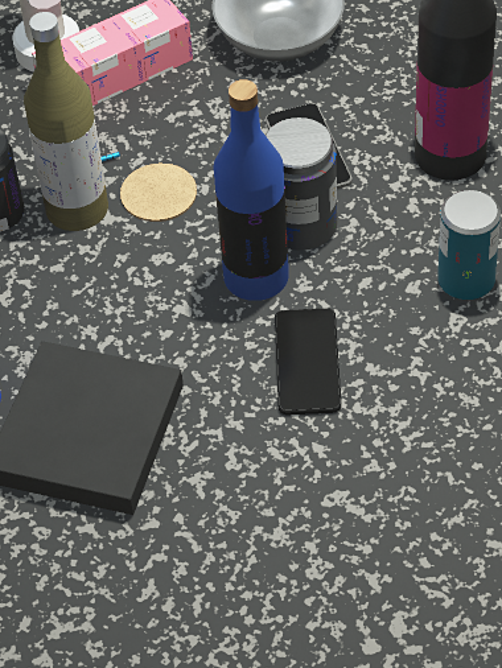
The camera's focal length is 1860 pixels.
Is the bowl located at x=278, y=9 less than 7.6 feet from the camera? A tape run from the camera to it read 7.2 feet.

yes

